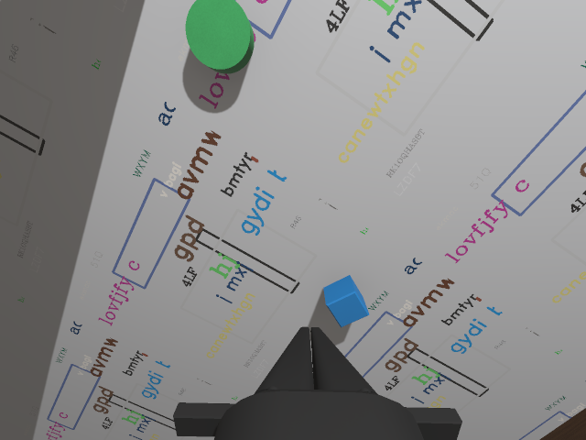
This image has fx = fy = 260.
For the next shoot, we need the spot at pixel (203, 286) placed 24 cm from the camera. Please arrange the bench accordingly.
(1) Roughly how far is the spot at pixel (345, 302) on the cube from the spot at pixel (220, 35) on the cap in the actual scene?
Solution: 19.3 cm.
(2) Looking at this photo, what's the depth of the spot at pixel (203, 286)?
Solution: 22.6 cm.
